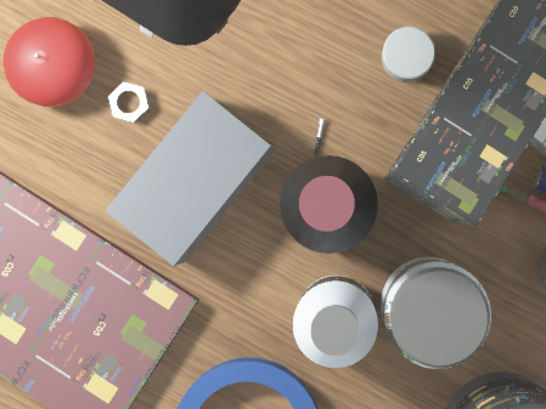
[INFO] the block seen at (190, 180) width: 63 mm
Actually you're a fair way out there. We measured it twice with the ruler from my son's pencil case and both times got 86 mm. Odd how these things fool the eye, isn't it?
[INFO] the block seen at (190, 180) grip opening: 86 mm
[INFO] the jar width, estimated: 88 mm
